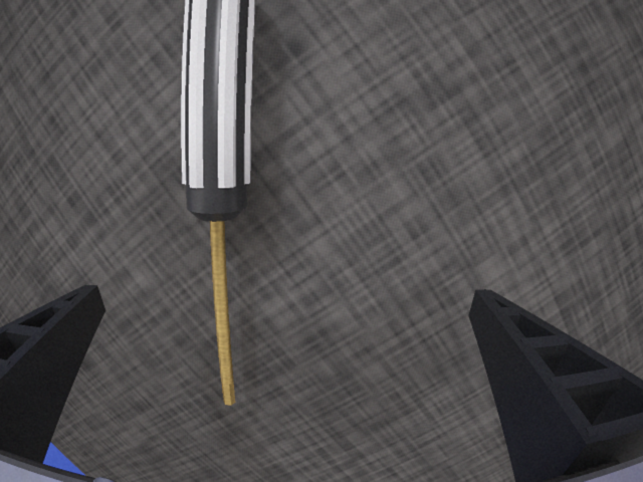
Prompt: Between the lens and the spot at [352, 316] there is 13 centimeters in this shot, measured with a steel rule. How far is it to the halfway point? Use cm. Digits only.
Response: 6.5

